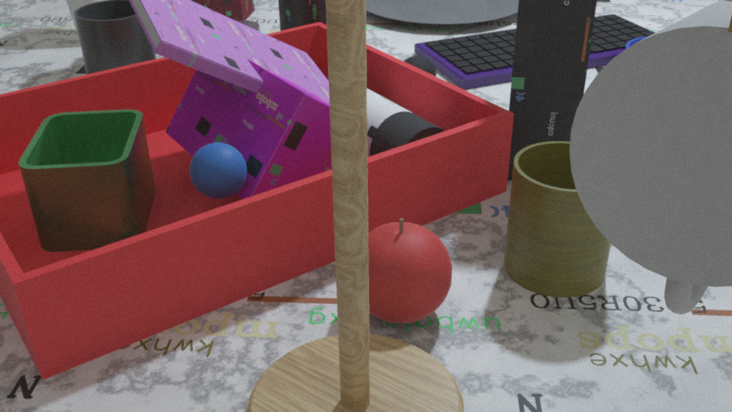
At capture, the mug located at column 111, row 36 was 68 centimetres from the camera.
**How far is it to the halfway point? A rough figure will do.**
It works out to 34 centimetres.

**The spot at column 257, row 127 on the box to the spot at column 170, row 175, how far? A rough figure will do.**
11 centimetres

